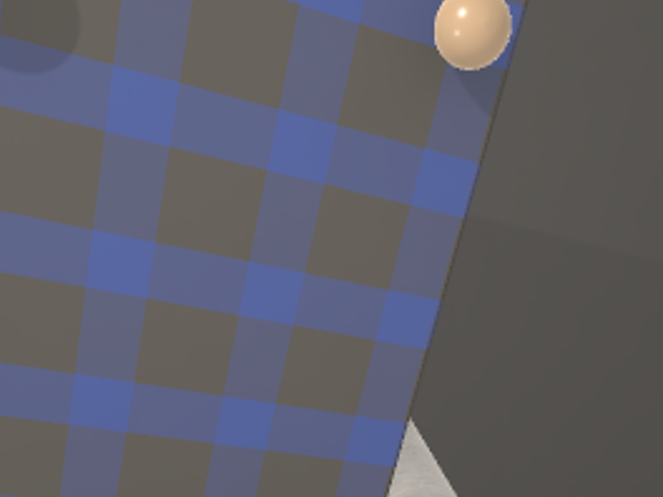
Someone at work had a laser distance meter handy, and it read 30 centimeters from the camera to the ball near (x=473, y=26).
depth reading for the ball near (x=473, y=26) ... 30 centimeters
